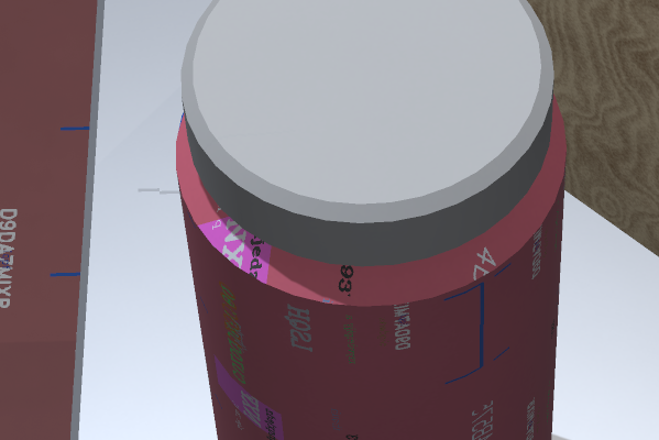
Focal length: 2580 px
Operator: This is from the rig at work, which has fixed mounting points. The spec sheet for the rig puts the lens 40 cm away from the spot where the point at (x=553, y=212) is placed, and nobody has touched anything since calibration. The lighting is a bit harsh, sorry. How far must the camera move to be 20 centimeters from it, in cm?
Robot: Going by the figure you gave, it's 20 centimeters.
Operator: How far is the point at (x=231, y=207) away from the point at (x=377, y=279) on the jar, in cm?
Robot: It comes to 2.4 centimeters.
